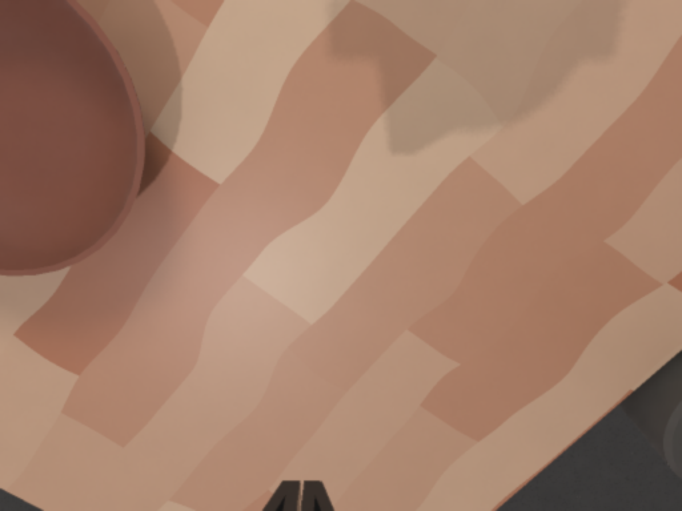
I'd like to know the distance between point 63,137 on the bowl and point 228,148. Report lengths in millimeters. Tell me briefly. The distance is about 80mm.
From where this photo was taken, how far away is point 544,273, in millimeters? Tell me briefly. The camera is 274mm from point 544,273.
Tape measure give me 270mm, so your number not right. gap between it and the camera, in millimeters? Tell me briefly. It's 270mm, as stated.
